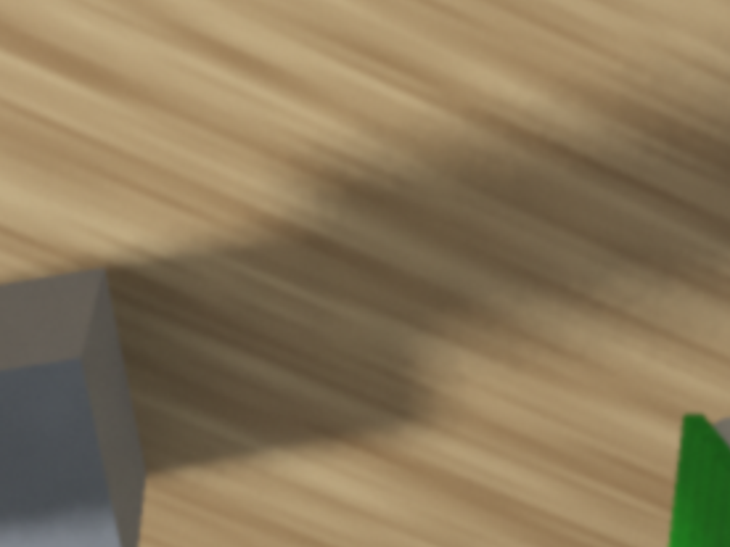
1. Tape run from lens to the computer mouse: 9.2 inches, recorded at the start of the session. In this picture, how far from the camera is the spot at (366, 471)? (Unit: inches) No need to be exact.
6 inches.
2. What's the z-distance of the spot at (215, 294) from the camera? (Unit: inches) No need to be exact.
6 inches.
